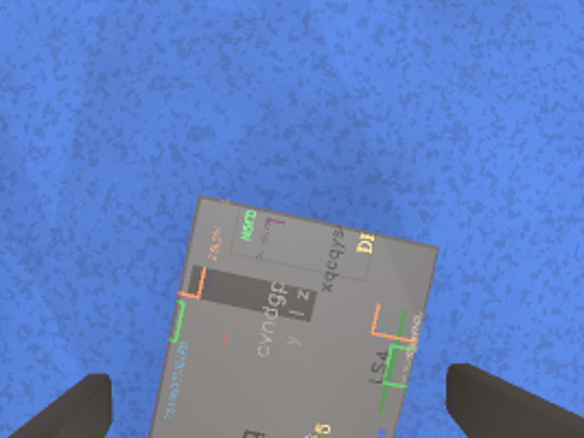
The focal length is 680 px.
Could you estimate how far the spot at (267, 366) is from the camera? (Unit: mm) 144mm
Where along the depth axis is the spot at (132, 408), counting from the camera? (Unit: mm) 168mm
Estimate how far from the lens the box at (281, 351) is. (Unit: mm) 145mm
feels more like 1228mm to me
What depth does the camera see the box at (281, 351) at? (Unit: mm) 145mm
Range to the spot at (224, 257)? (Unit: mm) 144mm
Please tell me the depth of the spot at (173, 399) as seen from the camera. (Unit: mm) 143mm
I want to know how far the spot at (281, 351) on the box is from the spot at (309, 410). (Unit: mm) 15mm
